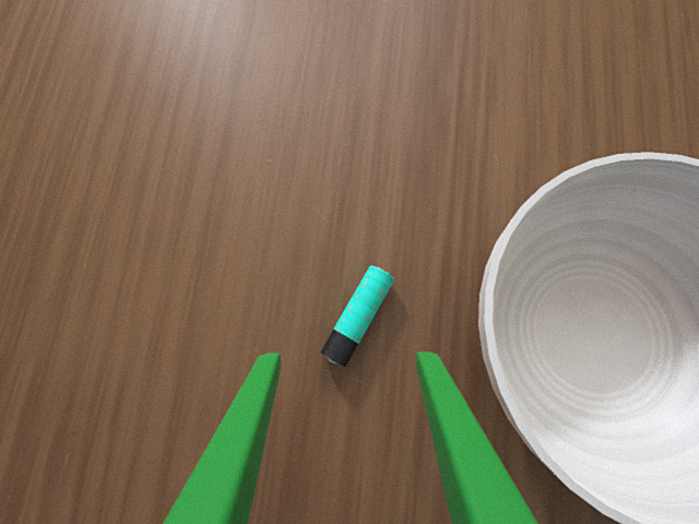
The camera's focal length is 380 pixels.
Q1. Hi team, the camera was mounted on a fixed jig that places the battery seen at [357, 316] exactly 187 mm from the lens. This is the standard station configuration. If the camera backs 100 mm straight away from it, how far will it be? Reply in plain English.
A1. That would be 287 mm.

